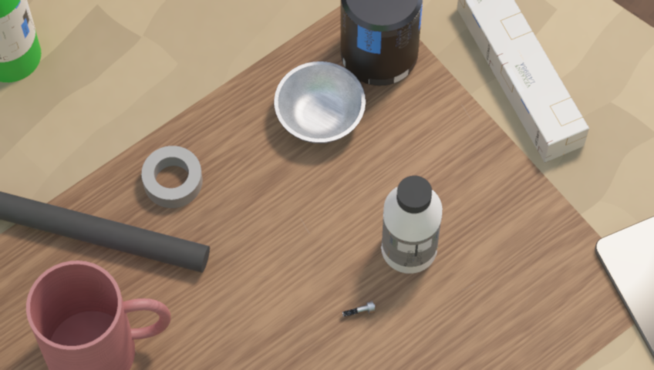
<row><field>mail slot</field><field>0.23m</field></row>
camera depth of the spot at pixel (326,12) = 1.8m
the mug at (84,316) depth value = 1.6m
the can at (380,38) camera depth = 1.6m
